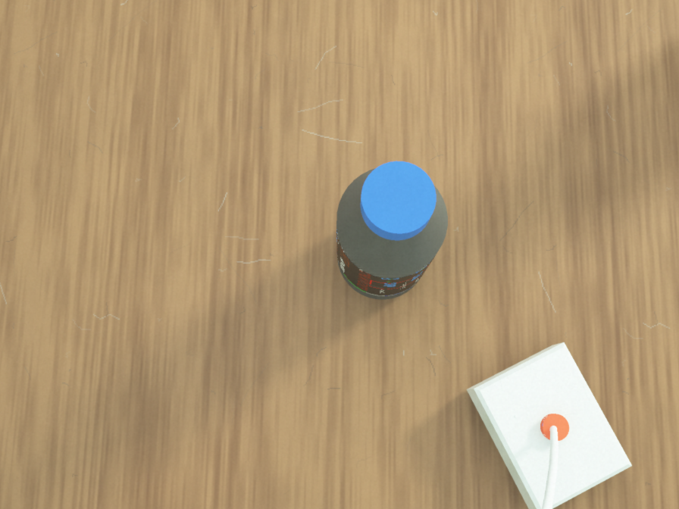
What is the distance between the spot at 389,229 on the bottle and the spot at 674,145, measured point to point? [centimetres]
~22.7 centimeters
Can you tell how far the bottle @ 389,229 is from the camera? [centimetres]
~30.1 centimeters
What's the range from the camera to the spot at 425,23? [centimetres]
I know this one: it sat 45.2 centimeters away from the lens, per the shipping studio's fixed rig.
45.2 centimeters
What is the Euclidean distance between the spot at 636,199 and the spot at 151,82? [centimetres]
~28.8 centimeters
